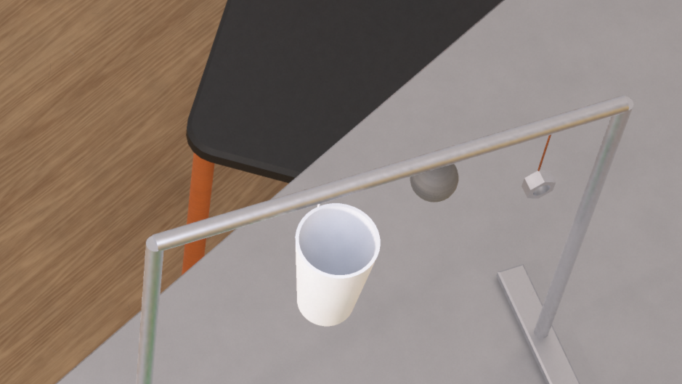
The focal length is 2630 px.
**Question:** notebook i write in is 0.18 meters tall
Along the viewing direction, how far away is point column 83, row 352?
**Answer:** It's 3.64 meters away.

